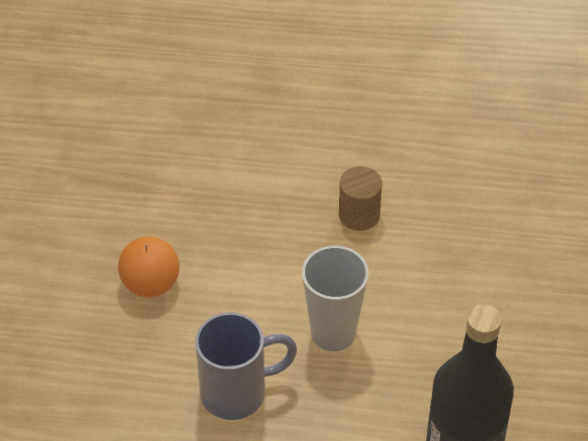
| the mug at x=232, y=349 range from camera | 1.72 meters |
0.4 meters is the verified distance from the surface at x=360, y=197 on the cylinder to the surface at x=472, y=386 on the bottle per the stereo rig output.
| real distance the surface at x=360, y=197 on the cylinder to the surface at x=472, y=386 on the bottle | 0.4 meters |
